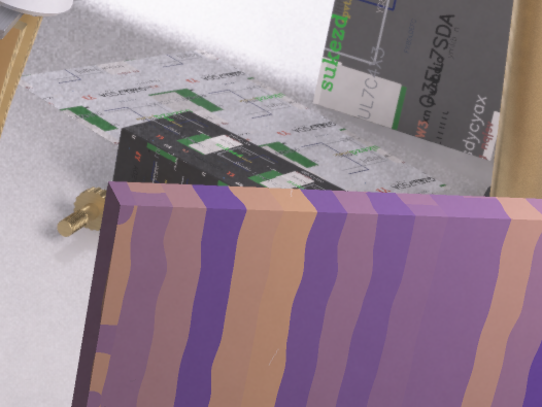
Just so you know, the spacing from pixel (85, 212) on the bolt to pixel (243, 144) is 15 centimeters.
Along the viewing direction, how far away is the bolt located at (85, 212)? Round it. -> 154 centimeters.
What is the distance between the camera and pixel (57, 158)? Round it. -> 169 centimeters.
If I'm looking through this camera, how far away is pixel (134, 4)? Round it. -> 211 centimeters.
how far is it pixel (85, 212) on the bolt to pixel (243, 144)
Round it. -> 15 centimeters.
